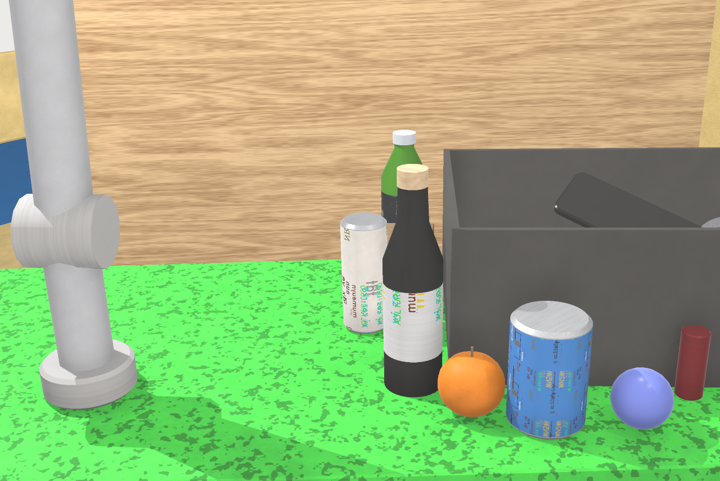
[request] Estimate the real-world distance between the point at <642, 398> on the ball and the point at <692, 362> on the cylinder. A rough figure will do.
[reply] About 4 in.
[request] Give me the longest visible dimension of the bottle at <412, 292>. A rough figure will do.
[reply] About 9 in.
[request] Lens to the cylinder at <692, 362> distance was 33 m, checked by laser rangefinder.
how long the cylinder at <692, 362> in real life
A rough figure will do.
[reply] About 3 in.
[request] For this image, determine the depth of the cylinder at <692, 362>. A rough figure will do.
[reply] About 33 in, going by the photo. Is 33 m a typo?
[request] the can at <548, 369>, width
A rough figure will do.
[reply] About 3 in.
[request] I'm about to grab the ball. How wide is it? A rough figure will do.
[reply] About 2 in.
